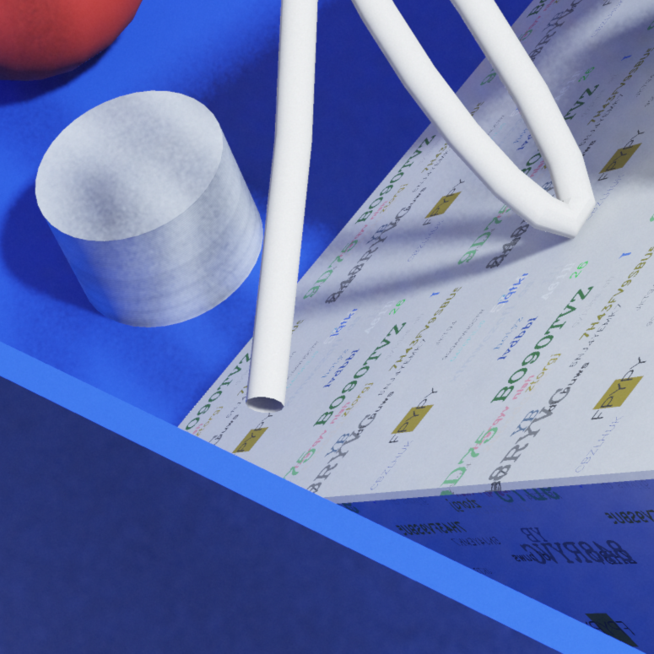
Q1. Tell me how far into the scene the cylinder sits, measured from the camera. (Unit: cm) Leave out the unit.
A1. 60.1

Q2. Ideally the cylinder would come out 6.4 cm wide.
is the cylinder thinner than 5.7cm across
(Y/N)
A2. Y

